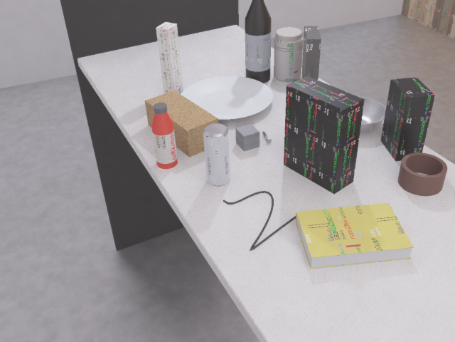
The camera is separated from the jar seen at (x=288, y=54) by 1480mm.
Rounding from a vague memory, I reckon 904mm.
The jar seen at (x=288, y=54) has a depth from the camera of 1480mm.
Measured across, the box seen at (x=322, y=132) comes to 162mm.
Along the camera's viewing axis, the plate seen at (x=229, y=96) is 1464mm out.
